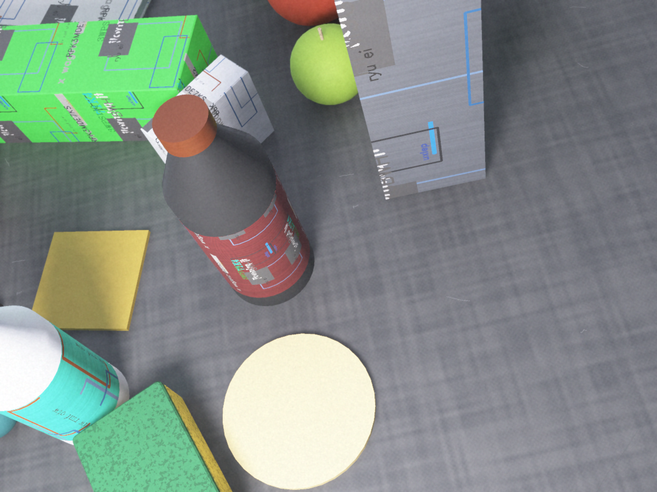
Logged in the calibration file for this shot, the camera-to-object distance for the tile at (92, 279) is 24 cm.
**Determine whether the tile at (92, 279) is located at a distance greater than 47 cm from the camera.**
no

